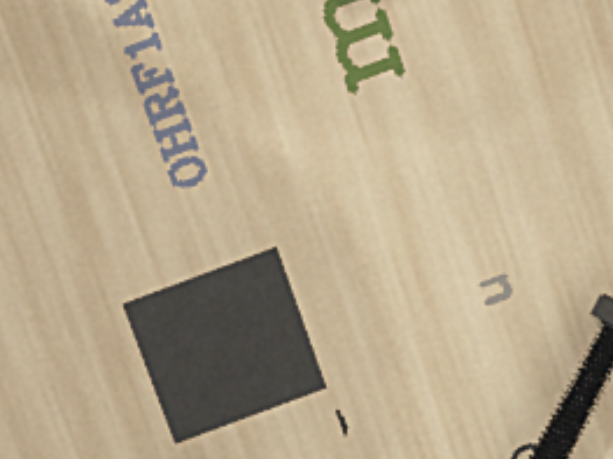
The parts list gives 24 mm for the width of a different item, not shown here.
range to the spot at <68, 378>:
149 mm
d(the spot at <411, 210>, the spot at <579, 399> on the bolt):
34 mm
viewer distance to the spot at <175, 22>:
146 mm
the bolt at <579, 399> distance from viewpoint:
160 mm
